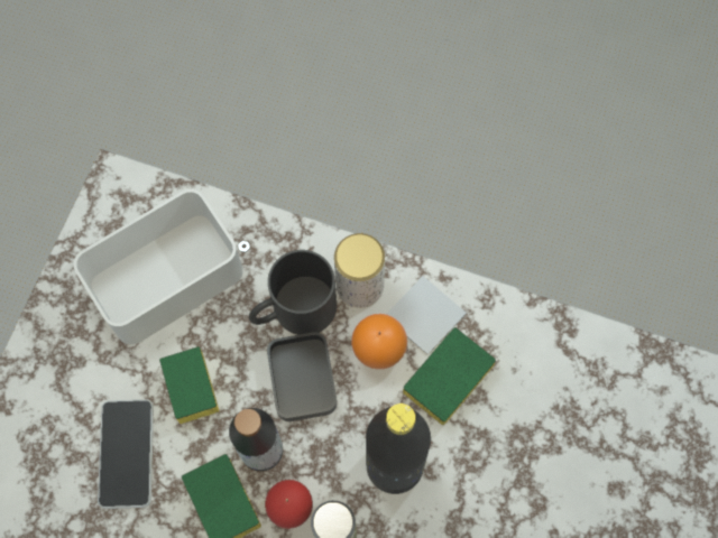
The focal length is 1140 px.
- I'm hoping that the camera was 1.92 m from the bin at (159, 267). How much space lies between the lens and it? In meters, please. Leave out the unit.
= 1.58
